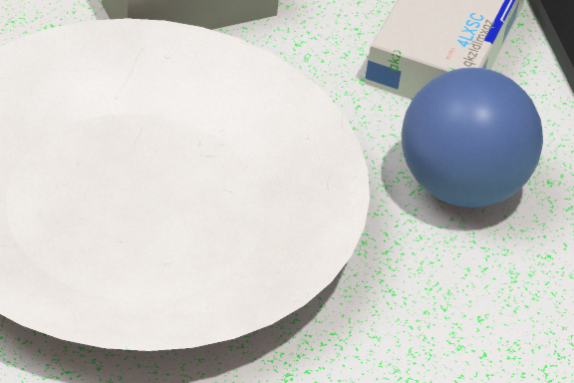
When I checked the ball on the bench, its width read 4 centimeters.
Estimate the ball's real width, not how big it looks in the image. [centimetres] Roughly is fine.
4
